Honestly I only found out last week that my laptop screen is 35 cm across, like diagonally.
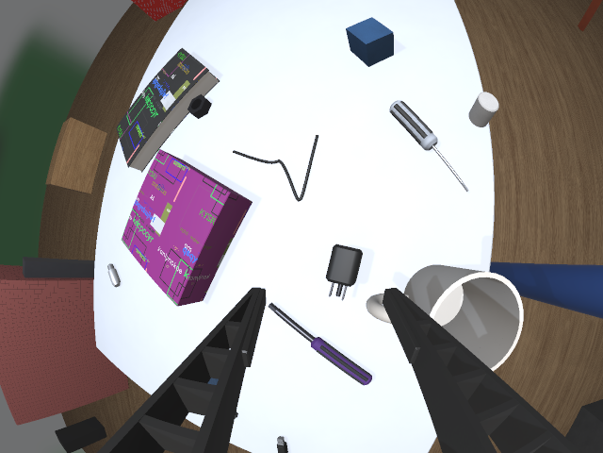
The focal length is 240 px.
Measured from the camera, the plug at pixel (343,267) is 21.2 cm away.
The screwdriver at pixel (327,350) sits 22.6 cm from the camera.
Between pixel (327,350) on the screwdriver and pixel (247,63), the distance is 41 cm.
